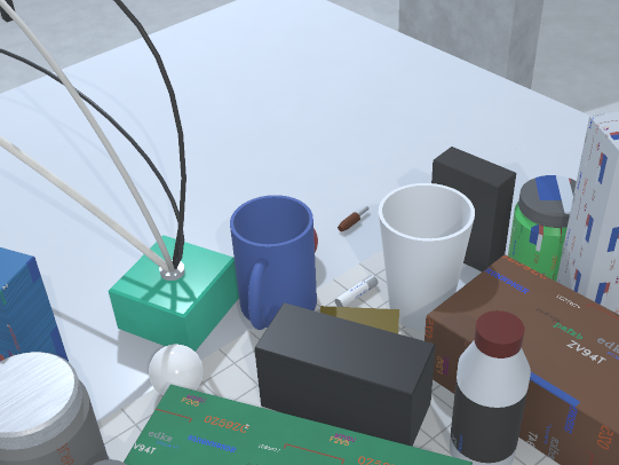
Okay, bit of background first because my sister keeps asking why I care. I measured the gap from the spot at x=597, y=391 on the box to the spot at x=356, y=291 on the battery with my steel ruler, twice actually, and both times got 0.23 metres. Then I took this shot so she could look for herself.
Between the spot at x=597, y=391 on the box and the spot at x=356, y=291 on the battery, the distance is 0.23 metres.
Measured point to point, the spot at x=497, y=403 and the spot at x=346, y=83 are 0.57 metres apart.
